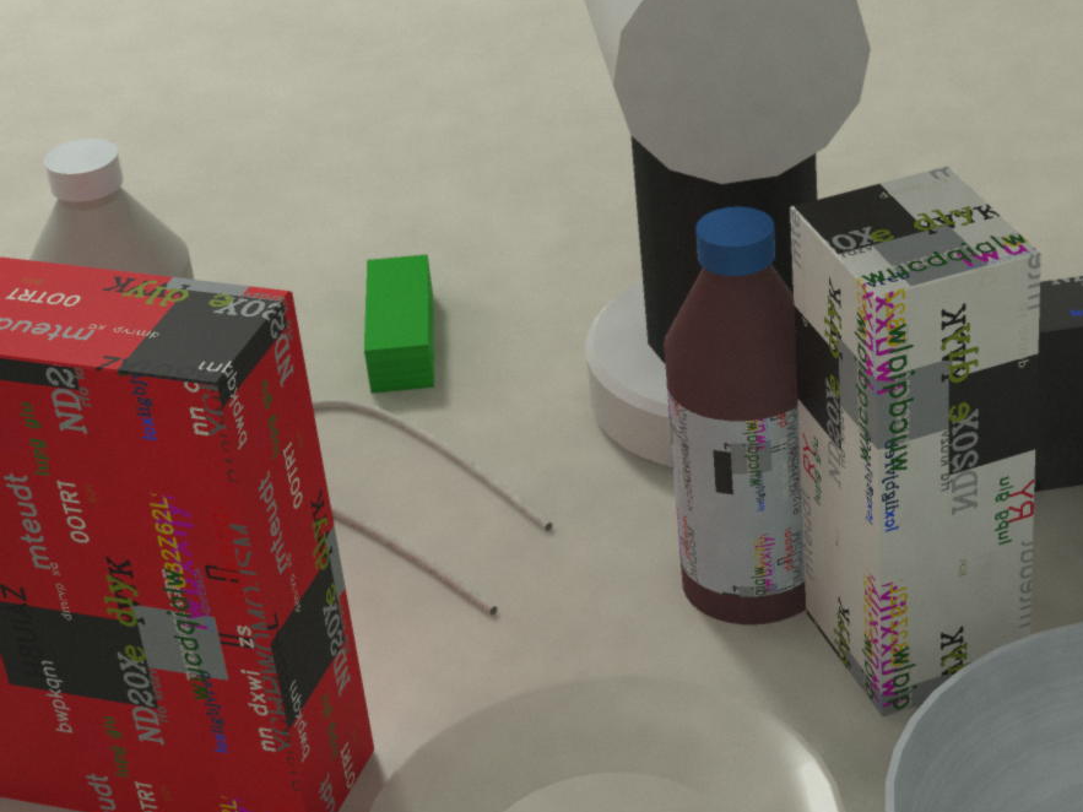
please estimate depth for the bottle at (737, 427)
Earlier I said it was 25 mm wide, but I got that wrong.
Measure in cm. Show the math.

Actual size ≈ 5.1 cm
Opposite edges: (670, 419), (798, 414)
Apparent size = √((798 − 670)² + (419 − 414)²) = 128 px
Focal length ≈ 2490 px
Distance = focal length × actual size ÷ apparent size = 2490 × 5.1 ÷ 128 = 99.2 cm
